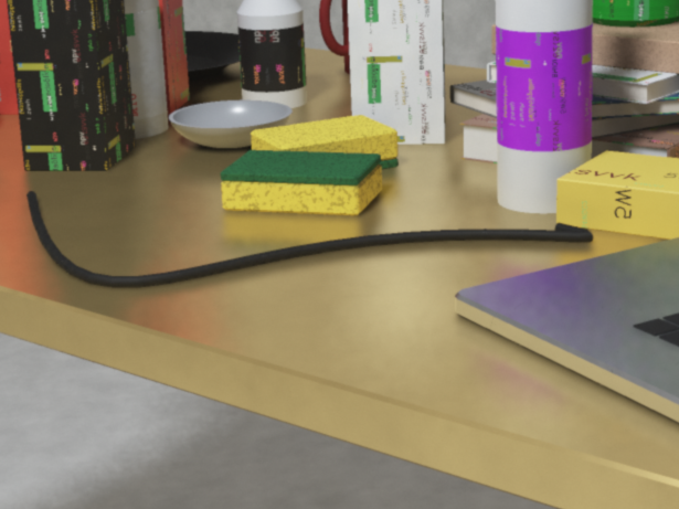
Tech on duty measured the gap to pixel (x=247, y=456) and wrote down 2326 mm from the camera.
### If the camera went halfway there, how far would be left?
1163 mm

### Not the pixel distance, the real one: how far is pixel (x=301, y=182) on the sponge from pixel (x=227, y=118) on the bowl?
249 mm

